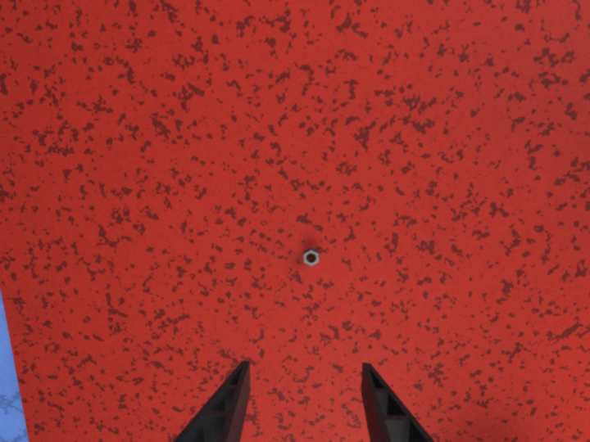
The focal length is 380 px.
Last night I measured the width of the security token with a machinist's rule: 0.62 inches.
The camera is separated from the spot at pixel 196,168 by 9.4 inches.
